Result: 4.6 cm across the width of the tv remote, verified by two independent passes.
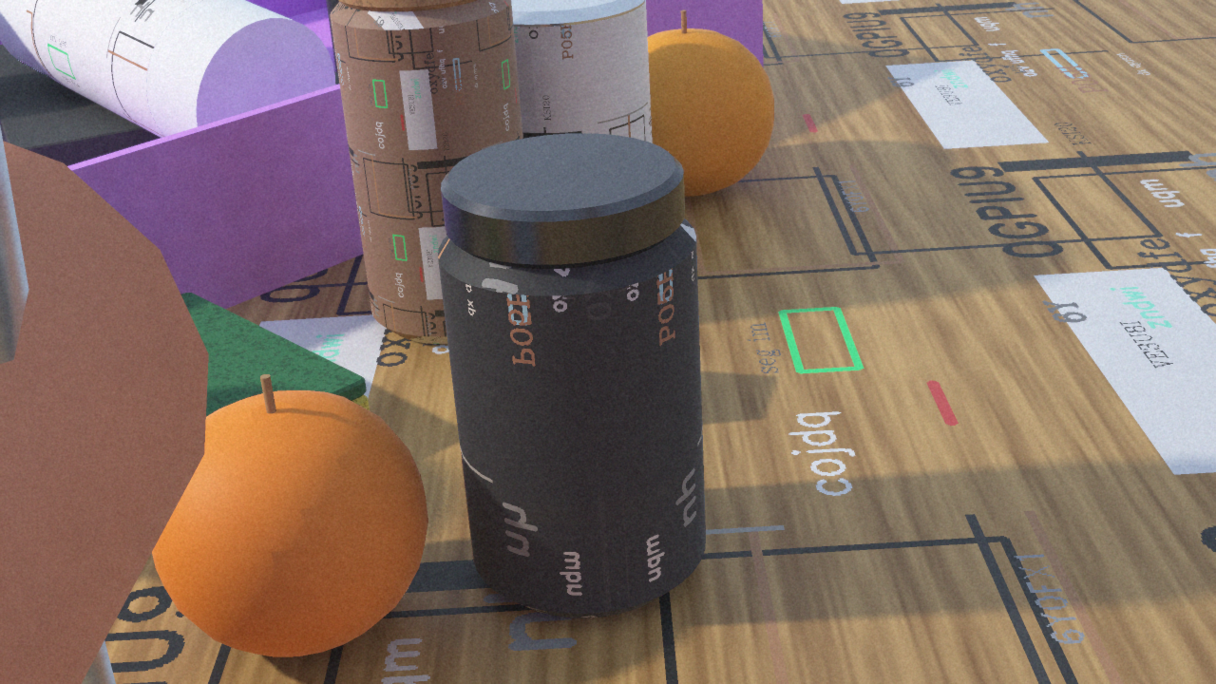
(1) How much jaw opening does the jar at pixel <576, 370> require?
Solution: 6.4 cm.
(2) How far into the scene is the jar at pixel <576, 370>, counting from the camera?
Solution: 35.9 cm.
